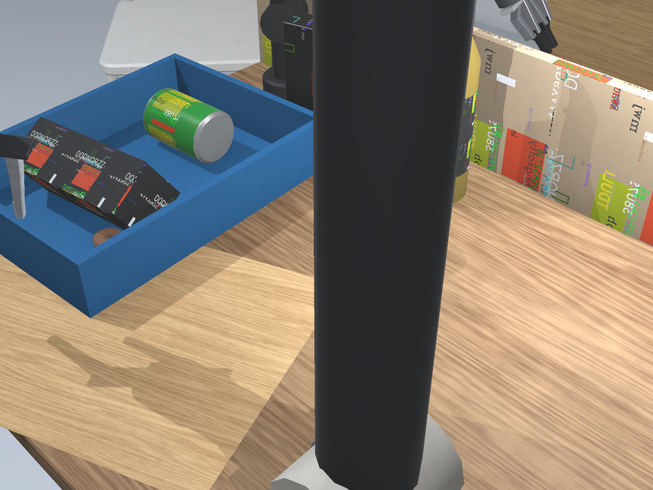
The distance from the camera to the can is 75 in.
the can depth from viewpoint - 75 in
